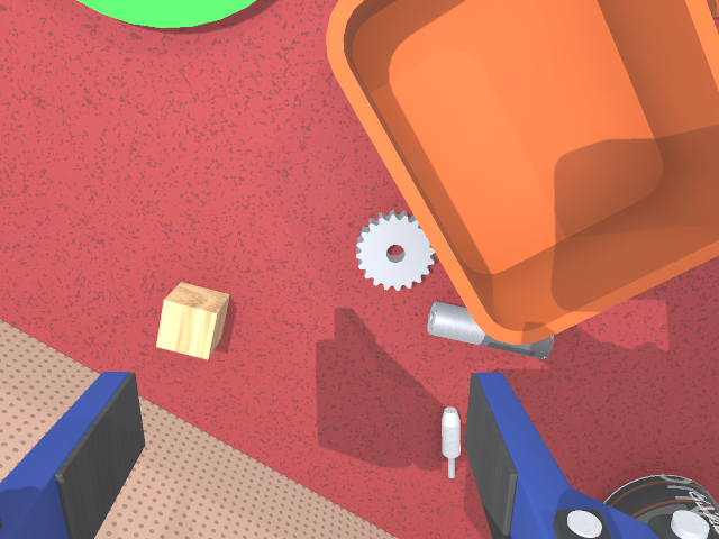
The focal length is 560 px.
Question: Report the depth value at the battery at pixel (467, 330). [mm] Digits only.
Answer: 294

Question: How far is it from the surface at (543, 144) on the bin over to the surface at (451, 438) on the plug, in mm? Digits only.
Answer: 172

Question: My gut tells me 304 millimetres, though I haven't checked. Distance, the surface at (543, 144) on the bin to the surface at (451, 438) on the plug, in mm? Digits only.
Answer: 172

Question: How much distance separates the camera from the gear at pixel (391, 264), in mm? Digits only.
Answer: 290

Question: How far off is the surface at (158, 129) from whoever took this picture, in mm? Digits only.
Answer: 283

